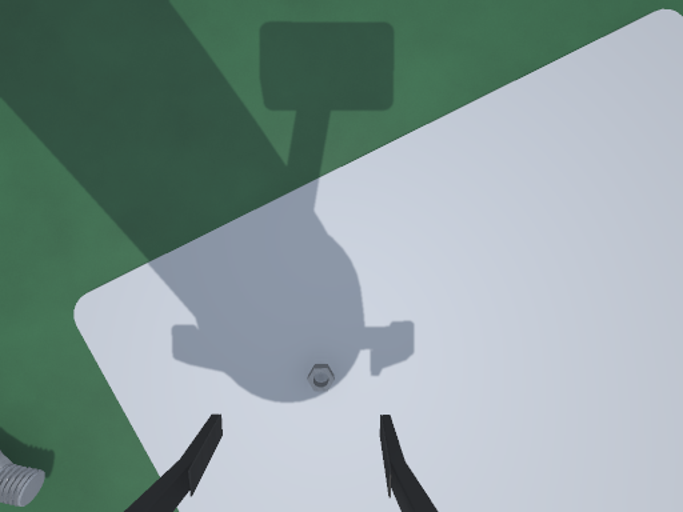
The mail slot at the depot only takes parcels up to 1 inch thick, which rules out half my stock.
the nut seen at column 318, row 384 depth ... 8 inches
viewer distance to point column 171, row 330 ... 7.9 inches
